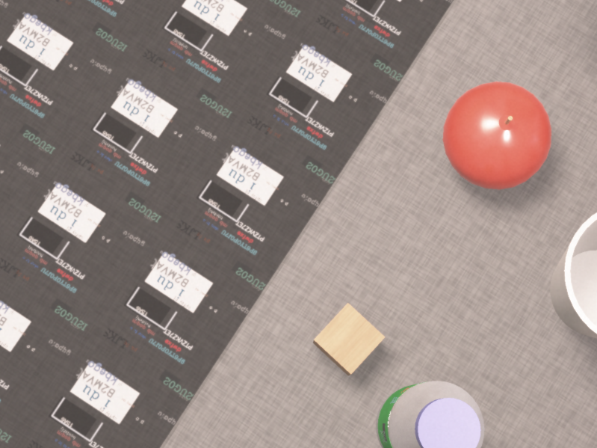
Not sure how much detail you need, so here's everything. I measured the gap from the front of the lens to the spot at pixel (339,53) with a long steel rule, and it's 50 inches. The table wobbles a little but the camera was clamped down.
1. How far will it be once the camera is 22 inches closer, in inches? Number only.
28
